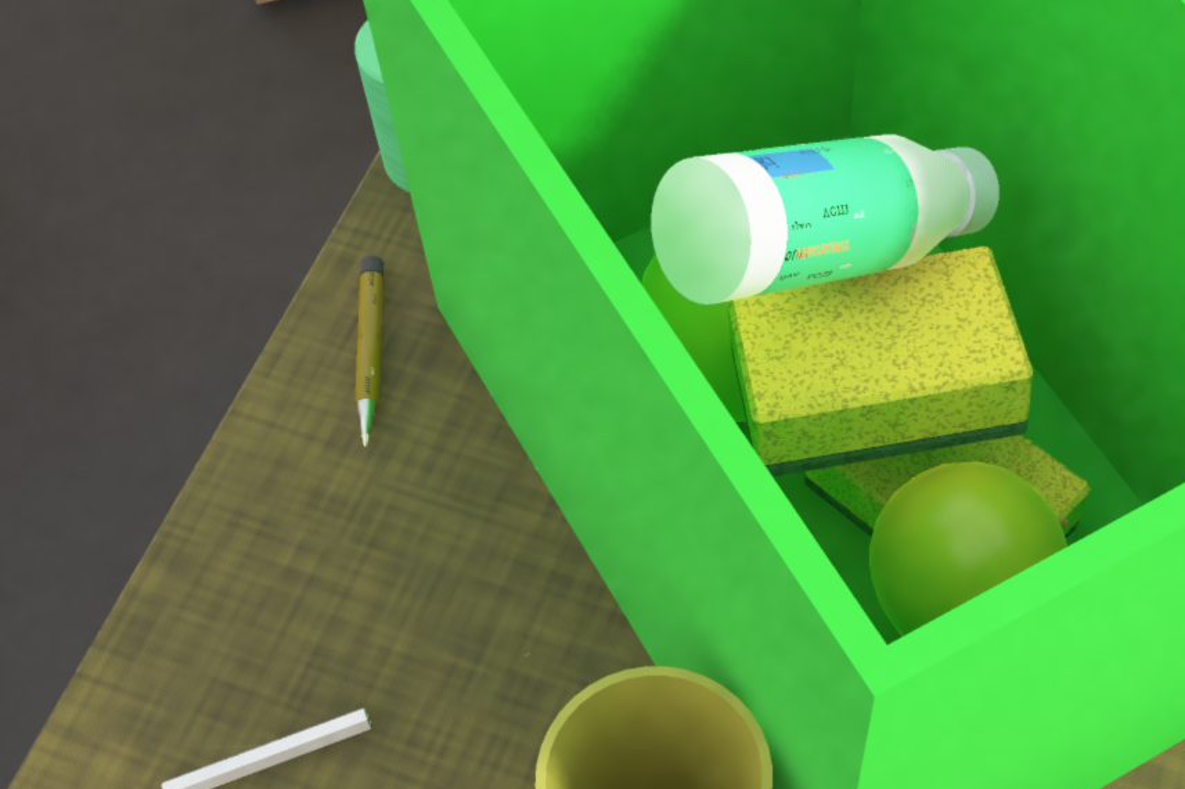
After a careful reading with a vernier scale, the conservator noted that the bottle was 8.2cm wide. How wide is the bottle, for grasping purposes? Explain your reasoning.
True size ≈ 8.2 cm (from the question)
There's nothing to calculate: the width is 8.2 cm.
